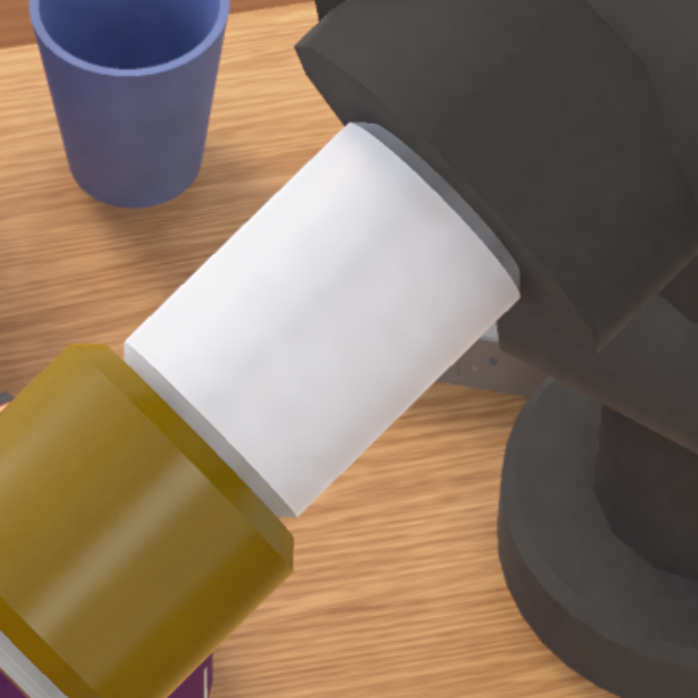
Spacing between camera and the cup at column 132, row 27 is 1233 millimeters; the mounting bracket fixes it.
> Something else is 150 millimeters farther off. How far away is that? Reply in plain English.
It works out to 1383 millimeters.
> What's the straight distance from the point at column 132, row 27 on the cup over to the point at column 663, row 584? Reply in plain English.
Taking depth into account, the point at column 132, row 27 on the cup and the point at column 663, row 584 are 281 millimeters apart.
